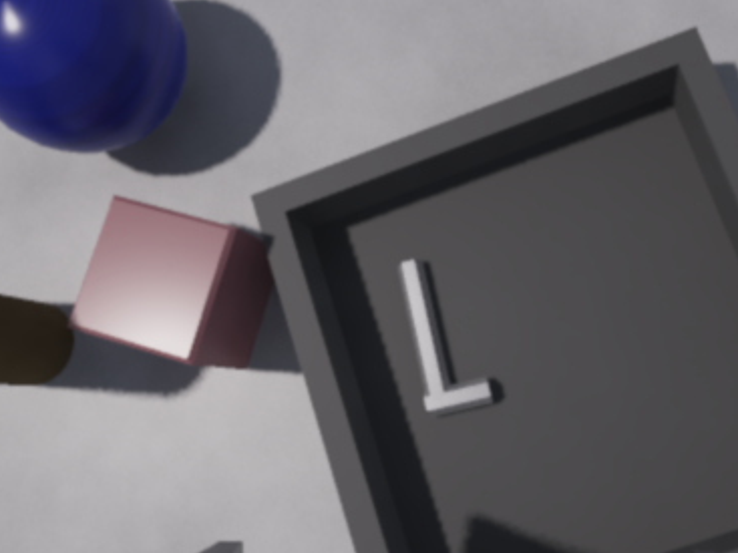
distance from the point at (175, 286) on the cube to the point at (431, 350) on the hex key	7 centimeters
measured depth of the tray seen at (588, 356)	20 centimeters
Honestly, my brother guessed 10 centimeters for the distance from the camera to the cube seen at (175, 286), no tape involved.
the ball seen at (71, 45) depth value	19 centimeters
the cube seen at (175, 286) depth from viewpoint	20 centimeters
